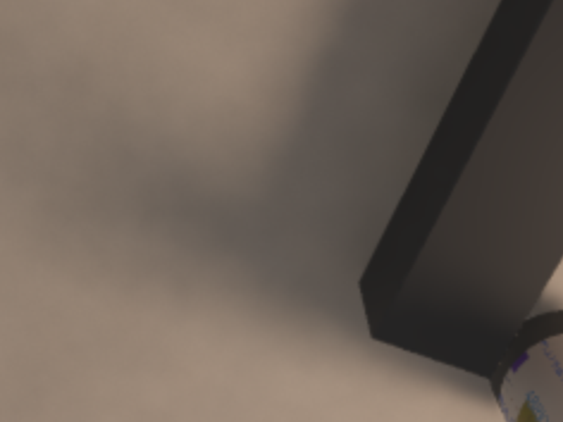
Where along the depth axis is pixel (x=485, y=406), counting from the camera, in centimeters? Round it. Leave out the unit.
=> 29
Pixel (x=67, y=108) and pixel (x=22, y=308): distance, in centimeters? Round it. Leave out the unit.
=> 7
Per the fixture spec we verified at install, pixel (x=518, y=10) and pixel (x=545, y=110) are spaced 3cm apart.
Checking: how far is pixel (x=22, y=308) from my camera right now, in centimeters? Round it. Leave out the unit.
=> 26
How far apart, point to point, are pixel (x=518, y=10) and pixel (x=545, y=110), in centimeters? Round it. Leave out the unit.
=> 3
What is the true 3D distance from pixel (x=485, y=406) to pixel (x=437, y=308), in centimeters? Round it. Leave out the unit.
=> 8
